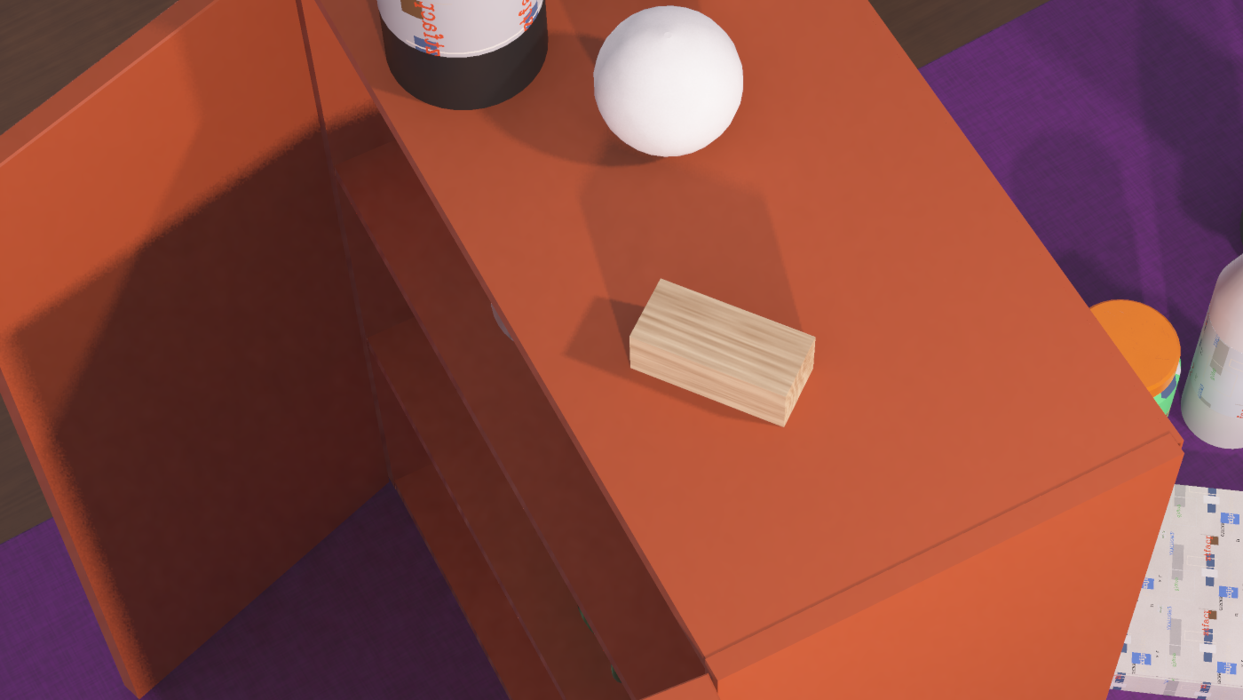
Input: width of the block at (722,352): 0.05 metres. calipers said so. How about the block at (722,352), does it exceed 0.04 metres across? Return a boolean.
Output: True
